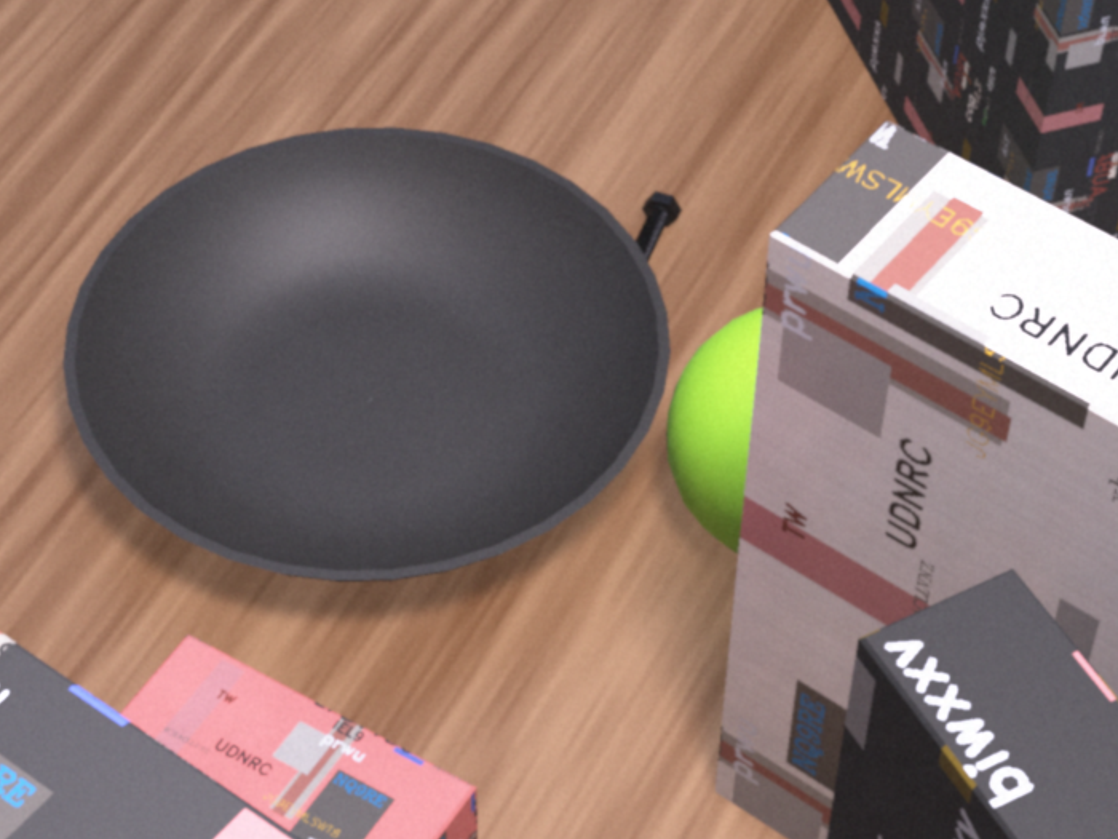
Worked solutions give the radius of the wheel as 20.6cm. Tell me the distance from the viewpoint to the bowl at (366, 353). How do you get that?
Physical size: about 15.7 cm
Endpoints: (64, 354), (670, 354)
Size in the image = 670 - 64 = 606 px
Focal length: about 2830 px
Depth = focal length * physical size / size in the image = 2830 * 15.7 / 606 = 73.3 cm
